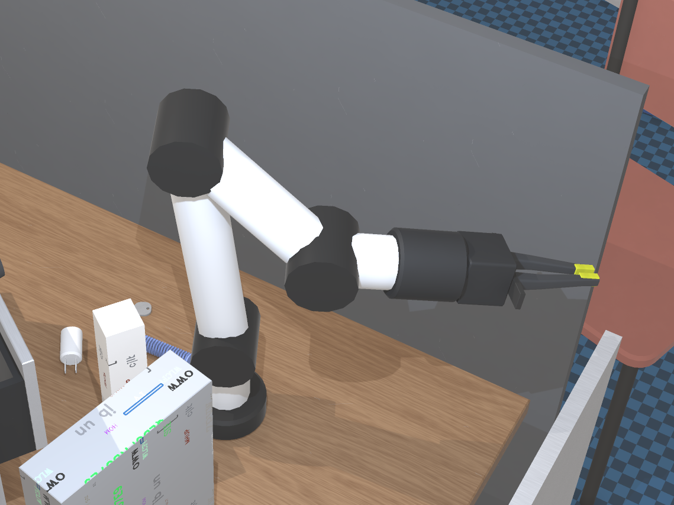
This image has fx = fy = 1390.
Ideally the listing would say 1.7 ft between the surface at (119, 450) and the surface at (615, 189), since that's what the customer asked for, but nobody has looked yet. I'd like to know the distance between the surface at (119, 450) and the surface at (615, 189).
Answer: Approximately 2.2 ft.
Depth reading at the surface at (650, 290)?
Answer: Approximately 8.1 ft.
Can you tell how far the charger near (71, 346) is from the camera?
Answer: Approximately 5.5 ft.
